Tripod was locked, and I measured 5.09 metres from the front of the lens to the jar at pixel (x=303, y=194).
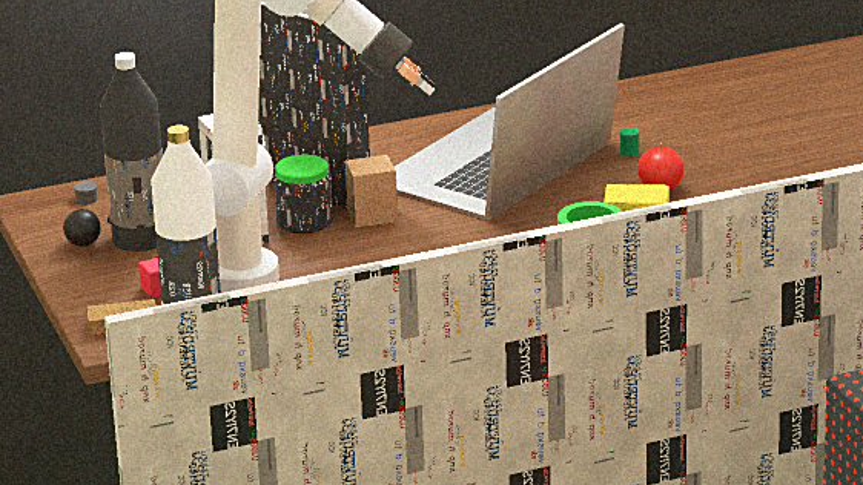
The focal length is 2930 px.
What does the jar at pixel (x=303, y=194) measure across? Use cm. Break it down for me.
Depth ≈ 509.0 cm (as stated)
Endpoints: (274, 195), (331, 192)
Size in pixels = sqrt((331 - 274)^2 + (195 - 192)^2) = 57 px
Real size = depth * size in pixels / focal length = 509.0 * 57 / 2930 = 9.9 cm
